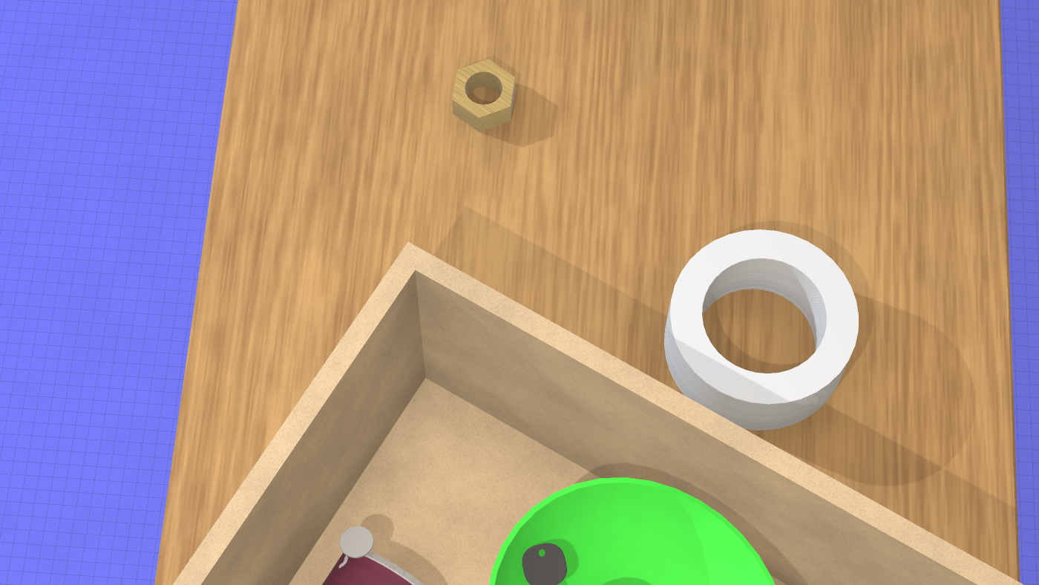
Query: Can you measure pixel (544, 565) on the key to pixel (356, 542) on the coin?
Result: It's about 123 mm.
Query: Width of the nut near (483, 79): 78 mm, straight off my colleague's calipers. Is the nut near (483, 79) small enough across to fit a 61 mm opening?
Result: No.
